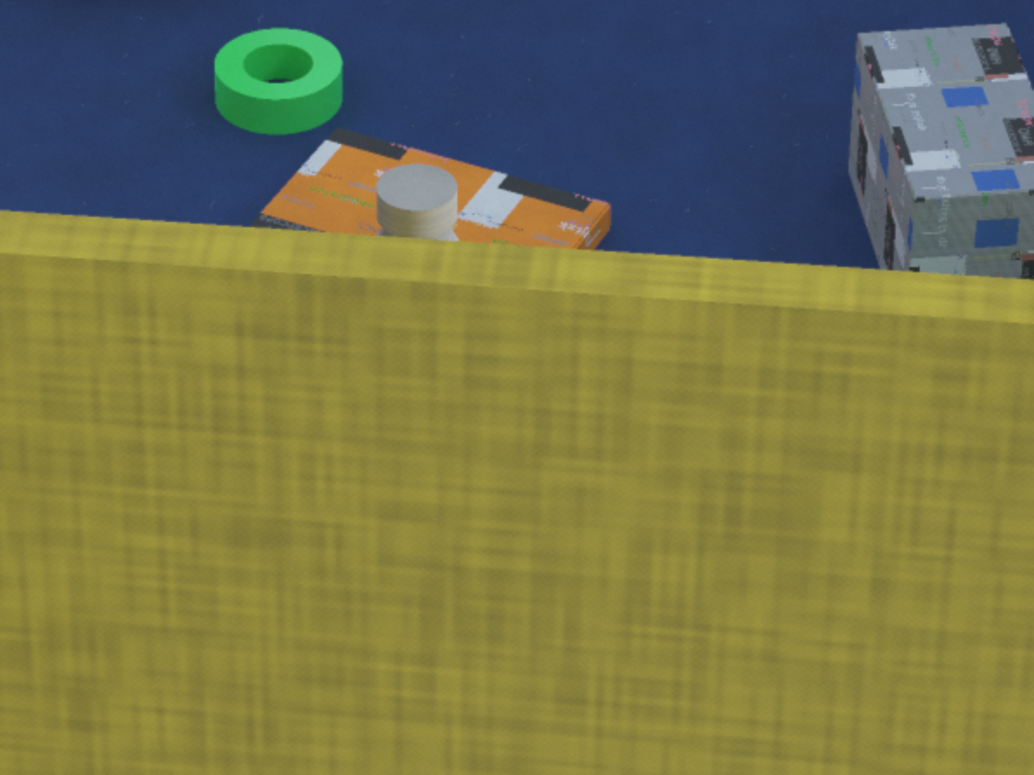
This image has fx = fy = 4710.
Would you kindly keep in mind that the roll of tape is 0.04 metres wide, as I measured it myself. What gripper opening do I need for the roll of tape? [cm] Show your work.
Real size ≈ 4.0 cm (as stated)
There's nothing to calculate: the width is 4.0 cm.
